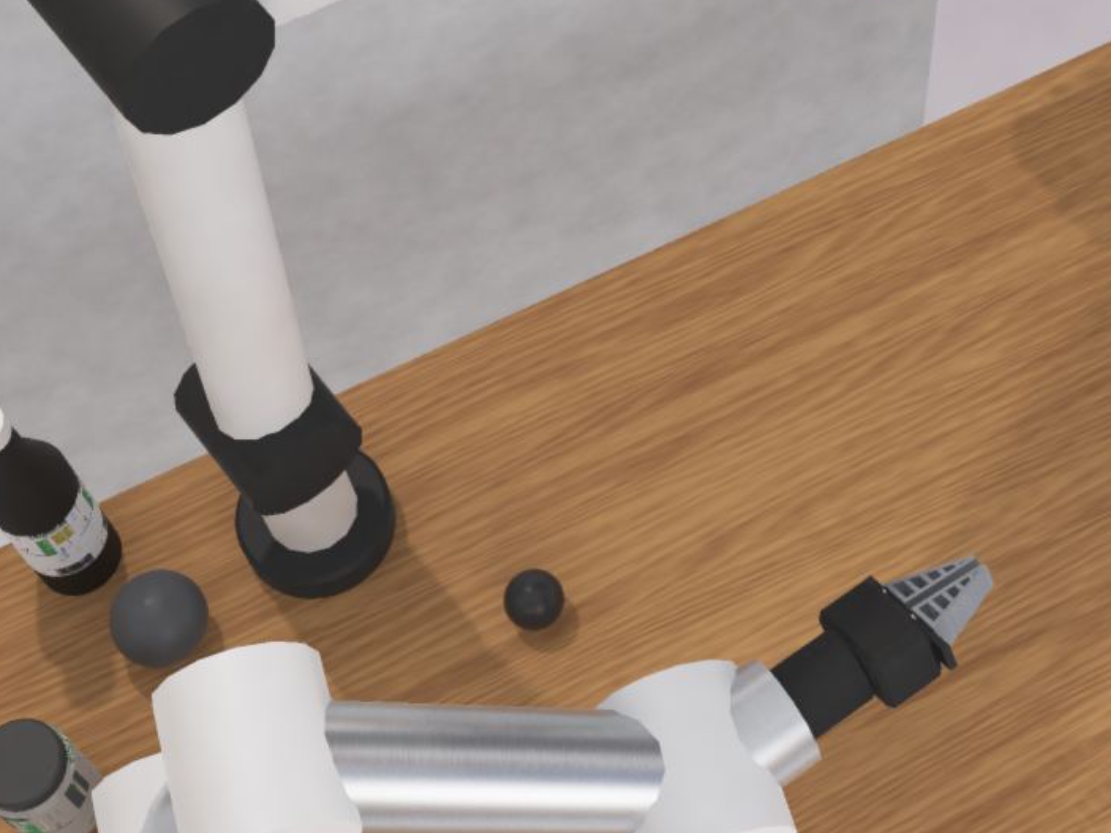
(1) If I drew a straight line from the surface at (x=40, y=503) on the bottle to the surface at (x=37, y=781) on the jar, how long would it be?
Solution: Just about 0.17m.
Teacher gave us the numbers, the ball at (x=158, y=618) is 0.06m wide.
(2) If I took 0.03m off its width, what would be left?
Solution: It works out to 0.03m.
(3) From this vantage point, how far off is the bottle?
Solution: It's 1.31m away.
